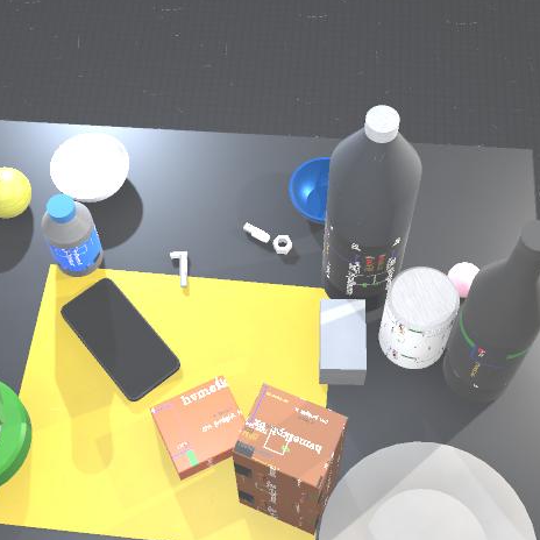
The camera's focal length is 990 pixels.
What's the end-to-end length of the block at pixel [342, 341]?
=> 3.6 inches
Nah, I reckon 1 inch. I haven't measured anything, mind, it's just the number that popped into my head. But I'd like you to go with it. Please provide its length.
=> 3.6 inches
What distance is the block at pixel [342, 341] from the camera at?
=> 41.7 inches
